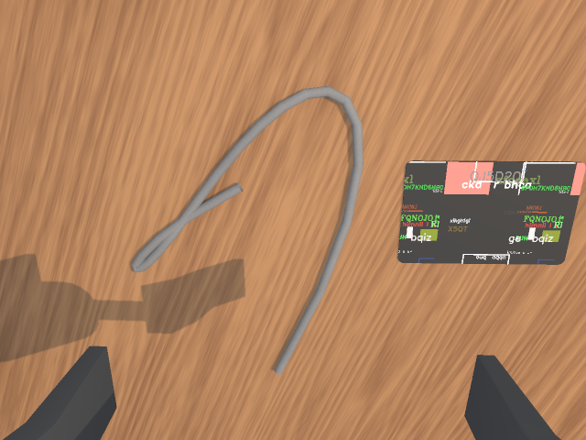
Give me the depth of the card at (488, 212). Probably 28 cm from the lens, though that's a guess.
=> 21.6 cm.
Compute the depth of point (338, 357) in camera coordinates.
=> It's about 24.7 cm away.
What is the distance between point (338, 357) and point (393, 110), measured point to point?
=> approx 13.9 cm
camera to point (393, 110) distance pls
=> I'd say 20.2 cm.
